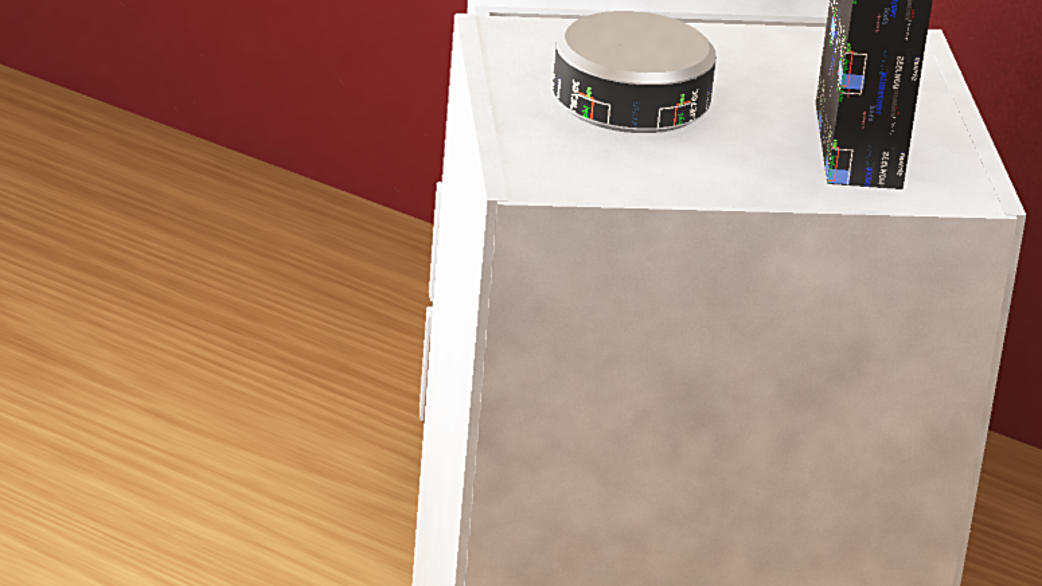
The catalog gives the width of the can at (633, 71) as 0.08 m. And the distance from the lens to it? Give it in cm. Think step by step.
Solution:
True span = 8.0 cm (from the question)
Edges: (554, 63), (713, 80)
Apparent span = √((713 − 554)² + (80 − 63)²) = 160 px
Focal length ≈ 3340 px
Depth = focal length × true span / apparent span = 3340 × 8.0 / 160 = 167.0 cm
